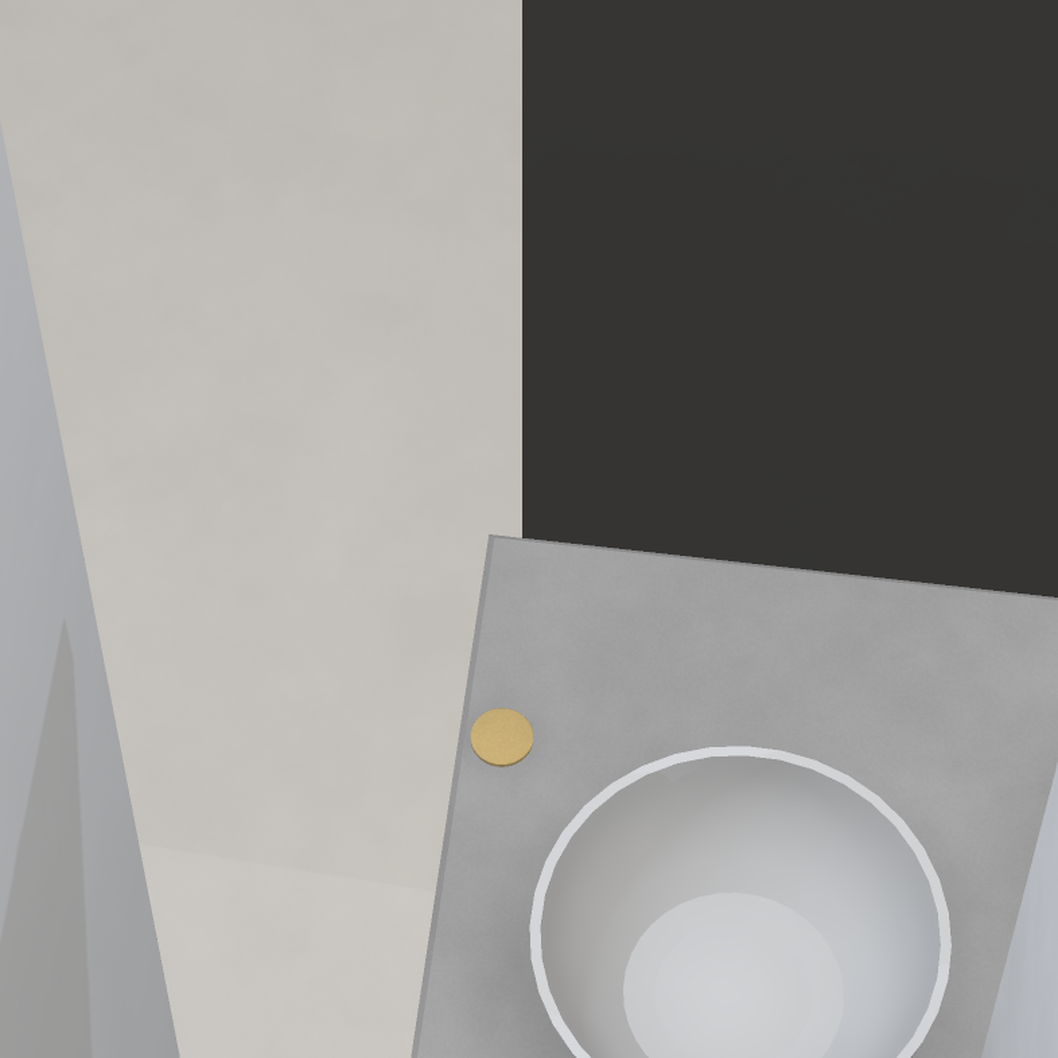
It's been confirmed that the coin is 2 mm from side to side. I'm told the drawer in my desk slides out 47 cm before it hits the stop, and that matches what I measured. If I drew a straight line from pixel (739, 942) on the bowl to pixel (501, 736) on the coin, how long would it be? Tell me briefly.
~10 cm
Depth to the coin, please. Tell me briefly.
Depth: 128 cm.
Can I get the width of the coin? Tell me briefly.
I think there's been a mix-up: it looks like 2 cm, not 2 mm.
